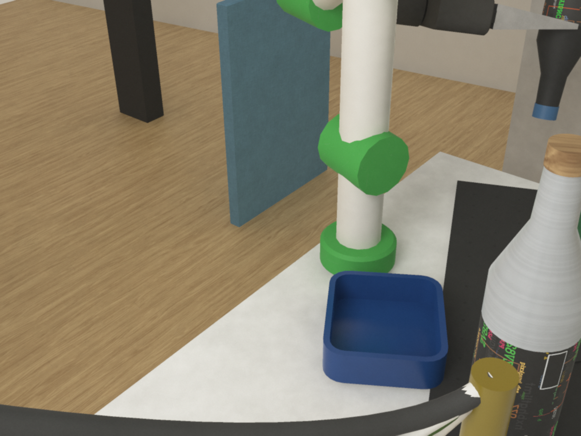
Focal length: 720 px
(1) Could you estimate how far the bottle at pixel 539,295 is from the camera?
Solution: It's 50.6 centimetres away.
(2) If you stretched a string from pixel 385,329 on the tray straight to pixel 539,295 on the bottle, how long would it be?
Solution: Just about 27.7 centimetres.
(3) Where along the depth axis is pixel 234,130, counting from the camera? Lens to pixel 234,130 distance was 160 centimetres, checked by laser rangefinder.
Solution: Using the given value, 160 centimetres.
